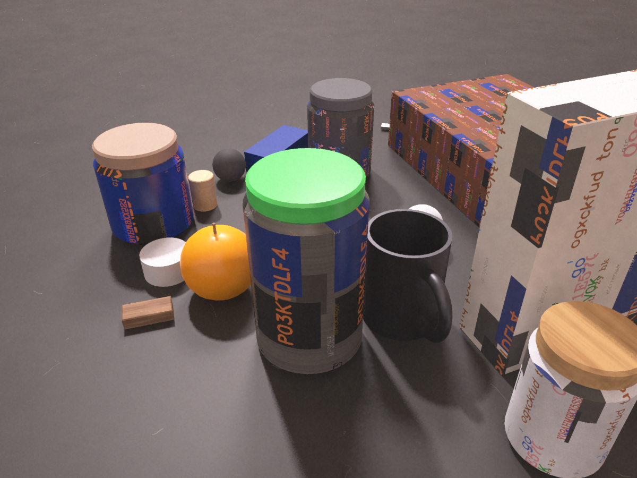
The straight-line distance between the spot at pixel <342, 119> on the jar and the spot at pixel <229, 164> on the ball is 0.14m.
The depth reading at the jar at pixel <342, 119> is 0.59m.
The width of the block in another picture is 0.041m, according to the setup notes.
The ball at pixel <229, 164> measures 0.04m across.
